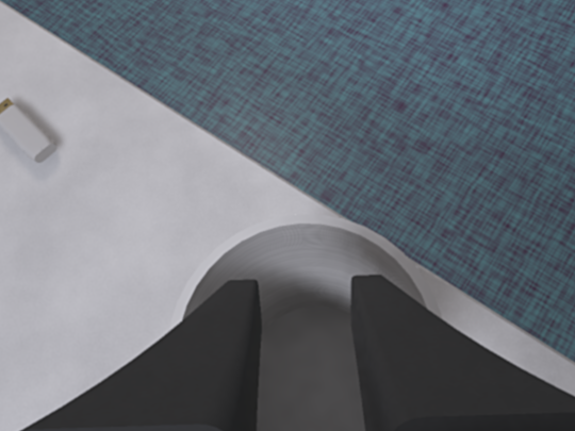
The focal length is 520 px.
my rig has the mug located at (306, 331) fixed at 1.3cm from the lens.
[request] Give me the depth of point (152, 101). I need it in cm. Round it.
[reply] 32cm
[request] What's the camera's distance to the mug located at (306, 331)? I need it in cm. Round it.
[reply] Roughly 25cm. The 1.3cm figure must have the wrong number or unit.
